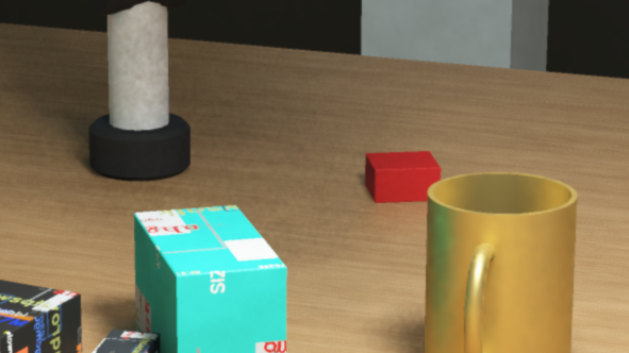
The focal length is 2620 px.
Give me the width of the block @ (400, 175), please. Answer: Approx. 0.05 m
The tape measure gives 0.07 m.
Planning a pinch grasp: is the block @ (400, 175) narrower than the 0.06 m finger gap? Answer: No
